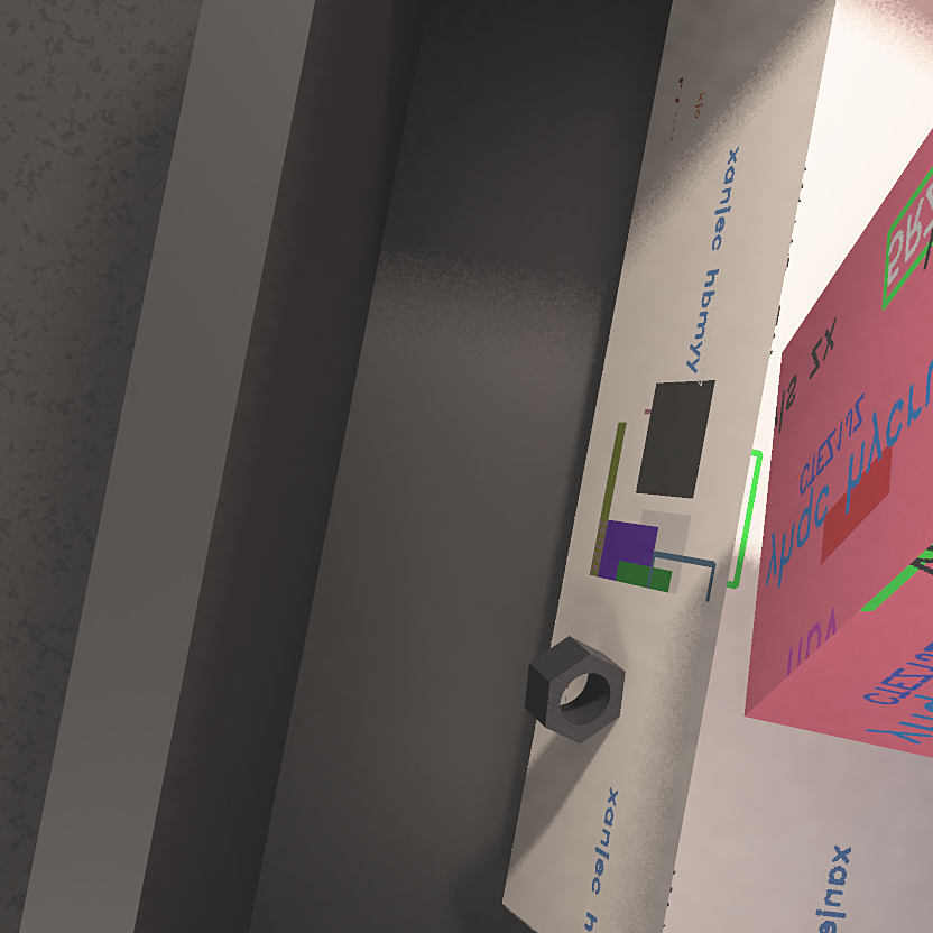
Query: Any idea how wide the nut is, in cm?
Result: 2
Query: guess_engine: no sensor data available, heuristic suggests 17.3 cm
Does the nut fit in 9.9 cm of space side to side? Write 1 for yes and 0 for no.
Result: 1
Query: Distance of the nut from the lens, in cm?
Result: 30.5
